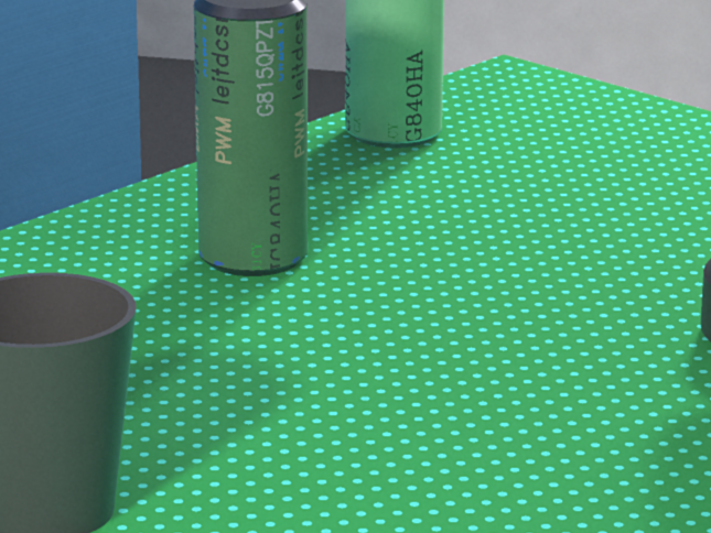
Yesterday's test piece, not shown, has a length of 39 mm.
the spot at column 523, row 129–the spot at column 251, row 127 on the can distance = 273 mm.
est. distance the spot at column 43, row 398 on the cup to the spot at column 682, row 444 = 281 mm.
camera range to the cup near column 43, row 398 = 1060 mm.
